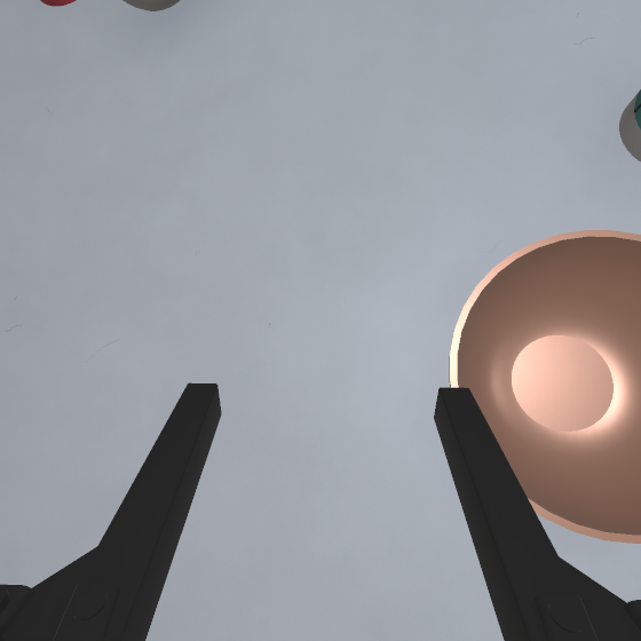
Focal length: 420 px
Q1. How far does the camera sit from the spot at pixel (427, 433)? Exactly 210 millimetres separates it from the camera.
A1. 210 millimetres

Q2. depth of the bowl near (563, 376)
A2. Around 204 millimetres

